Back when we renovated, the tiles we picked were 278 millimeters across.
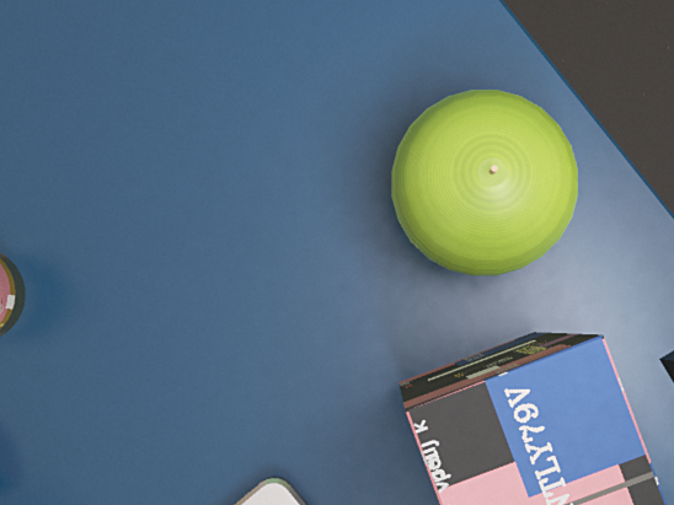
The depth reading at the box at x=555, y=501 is 357 millimeters.
